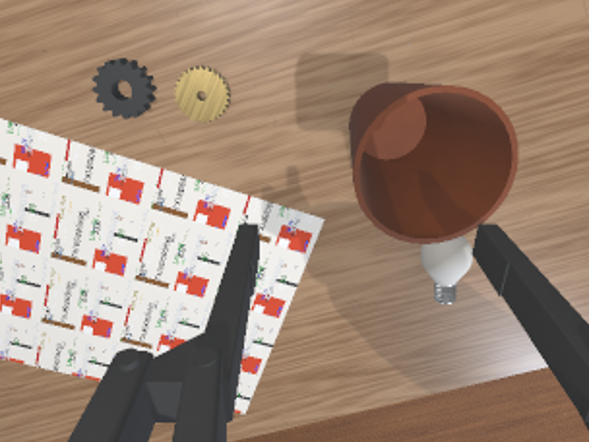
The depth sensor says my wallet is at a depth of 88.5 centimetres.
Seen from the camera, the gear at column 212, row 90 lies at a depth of 28.1 centimetres.
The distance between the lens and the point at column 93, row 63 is 28.2 centimetres.
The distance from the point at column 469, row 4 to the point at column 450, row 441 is 150.2 centimetres.
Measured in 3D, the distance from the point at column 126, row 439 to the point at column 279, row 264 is 27 centimetres.
